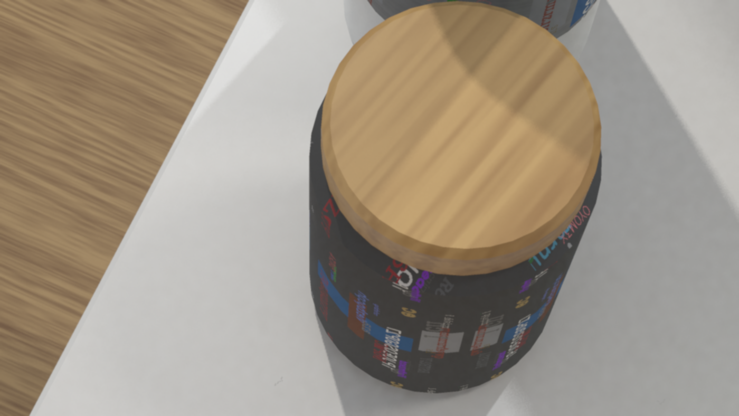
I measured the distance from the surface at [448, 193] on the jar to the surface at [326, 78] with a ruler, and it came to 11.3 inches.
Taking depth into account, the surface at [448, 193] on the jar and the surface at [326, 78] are 11.3 inches apart.
